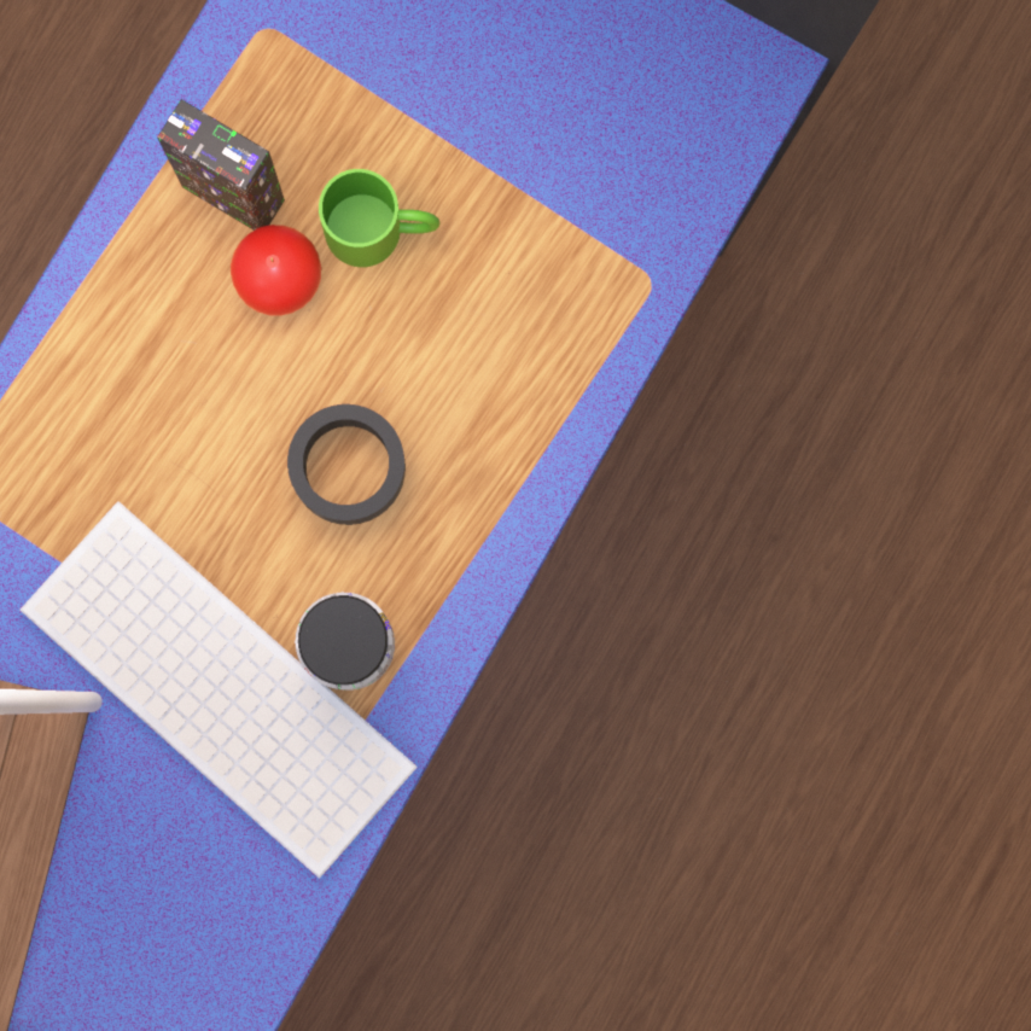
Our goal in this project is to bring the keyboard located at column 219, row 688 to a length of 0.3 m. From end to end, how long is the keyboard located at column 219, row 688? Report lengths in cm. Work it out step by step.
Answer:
Distance ~ 182.9 cm
Edges: (70, 555), (367, 822)
Size in pixels = sqrt((367 - 70)**2 + (822 - 555)**2) = 399 px
Focal length ~ 2060 px
True size = distance * size in pixels / focal length = 182.9 * 399 / 2060 = 35.4 cm
